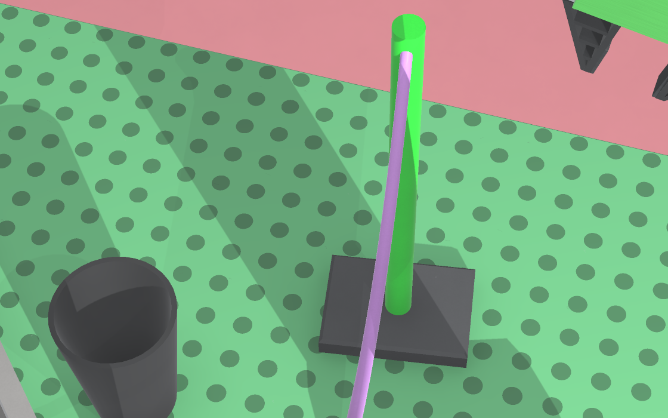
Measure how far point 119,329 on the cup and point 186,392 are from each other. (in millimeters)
55 millimetres
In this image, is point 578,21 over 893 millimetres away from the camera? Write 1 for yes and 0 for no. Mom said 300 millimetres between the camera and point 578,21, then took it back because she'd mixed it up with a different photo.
0
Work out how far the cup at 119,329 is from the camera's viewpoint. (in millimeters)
848 millimetres
